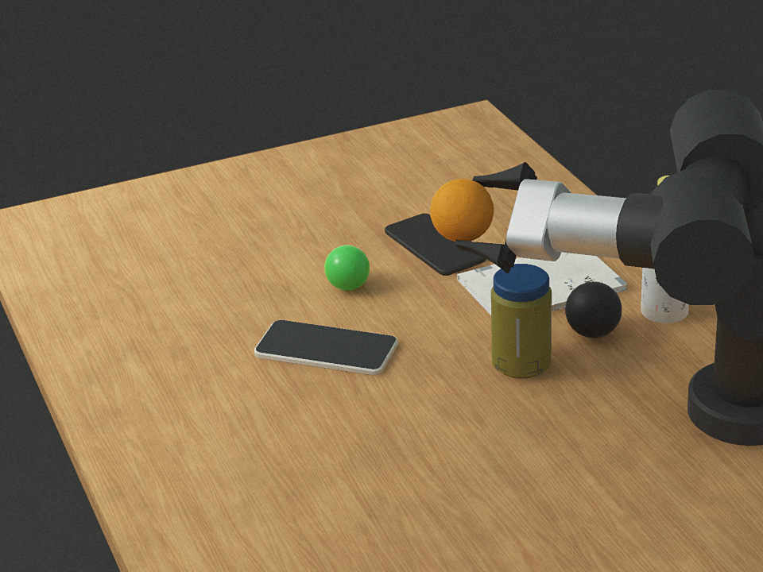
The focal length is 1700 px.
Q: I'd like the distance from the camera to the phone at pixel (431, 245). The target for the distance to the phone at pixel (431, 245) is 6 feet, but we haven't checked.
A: 7.2 feet.
